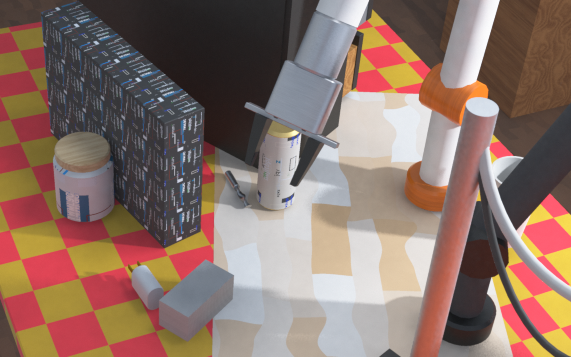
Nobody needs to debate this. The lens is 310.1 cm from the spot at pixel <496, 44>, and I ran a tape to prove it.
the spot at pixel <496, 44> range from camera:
310.1 cm
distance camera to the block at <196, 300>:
127.1 cm
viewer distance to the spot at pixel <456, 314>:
129.3 cm
